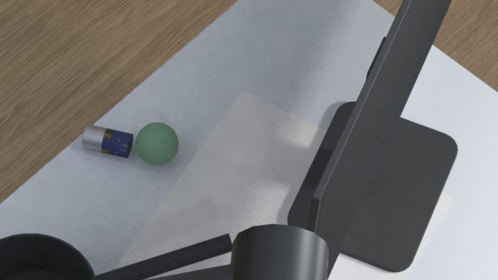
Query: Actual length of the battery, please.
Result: around 0.07 m
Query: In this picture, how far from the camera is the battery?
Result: around 1.89 m
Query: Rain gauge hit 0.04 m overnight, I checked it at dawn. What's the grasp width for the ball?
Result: around 0.06 m
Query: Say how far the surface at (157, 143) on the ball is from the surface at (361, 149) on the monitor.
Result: around 0.39 m
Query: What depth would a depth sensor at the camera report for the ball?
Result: around 1.86 m
